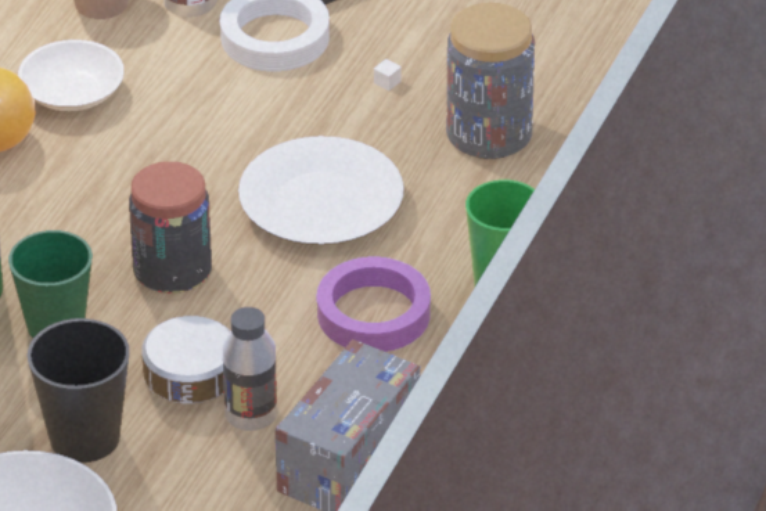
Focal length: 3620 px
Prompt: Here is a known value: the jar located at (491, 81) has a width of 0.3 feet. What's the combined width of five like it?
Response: 1.5 feet

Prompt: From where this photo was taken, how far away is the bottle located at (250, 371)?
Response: Approximately 11.6 feet

